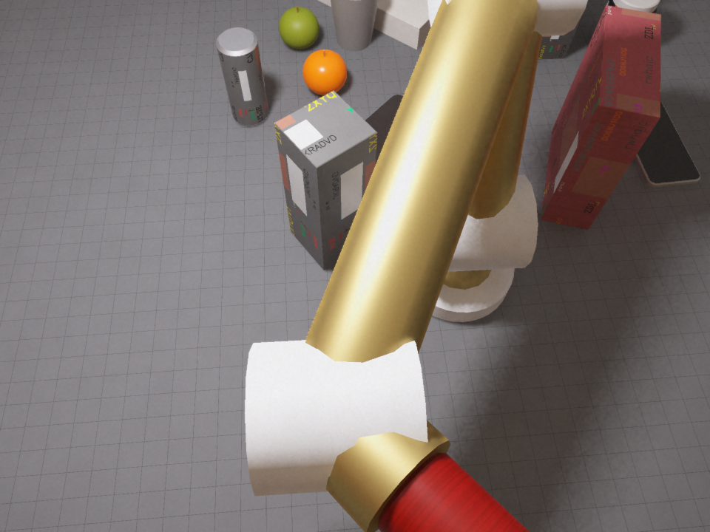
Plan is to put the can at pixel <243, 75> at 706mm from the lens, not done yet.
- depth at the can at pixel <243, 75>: 782mm
